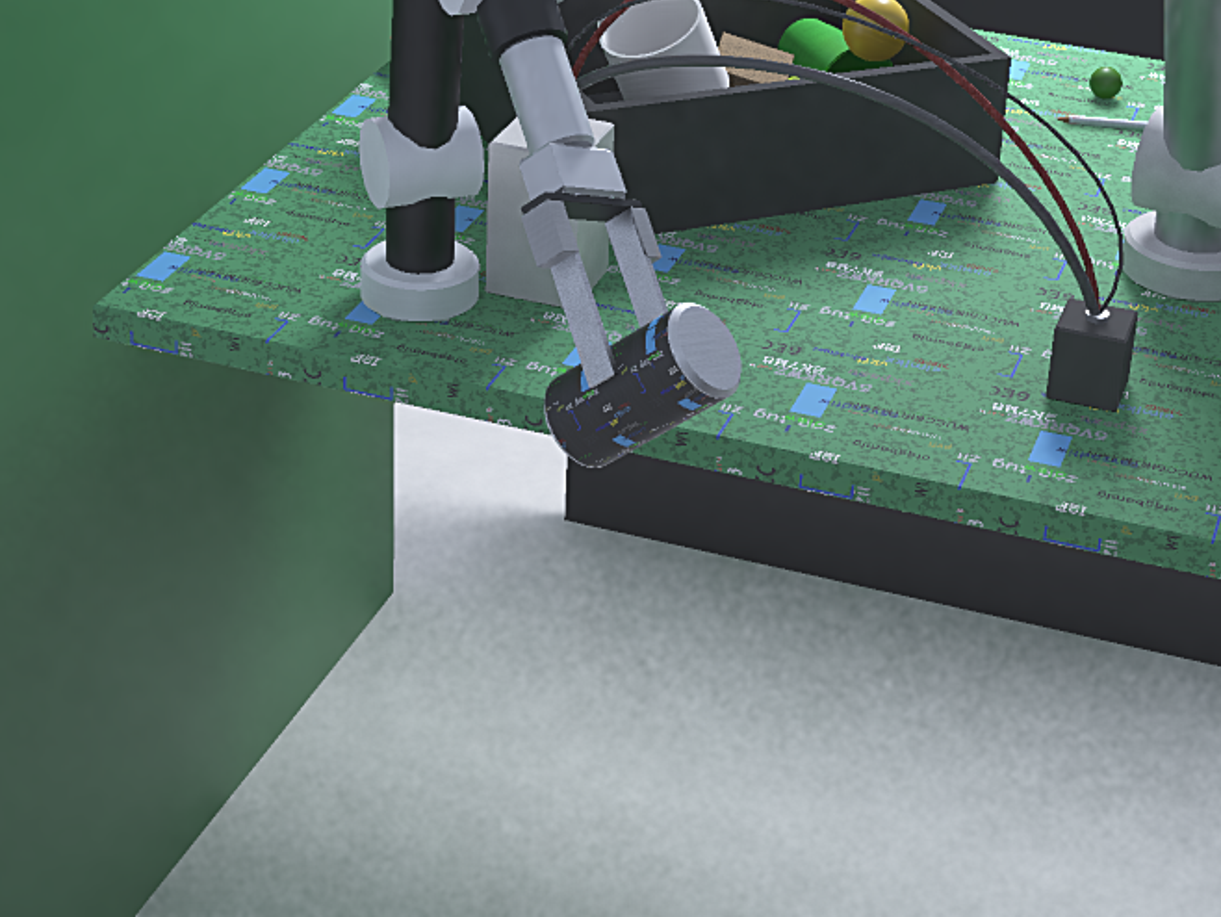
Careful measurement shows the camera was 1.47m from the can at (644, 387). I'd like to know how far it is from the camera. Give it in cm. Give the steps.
Distance from the camera = 147.0 cm (given)
Answer: 147.0 cm
